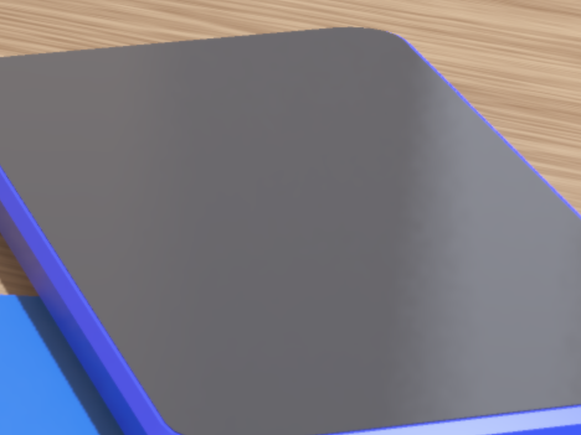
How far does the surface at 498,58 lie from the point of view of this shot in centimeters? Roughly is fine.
The depth is 67 cm.
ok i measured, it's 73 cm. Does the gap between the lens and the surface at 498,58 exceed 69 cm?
Yes
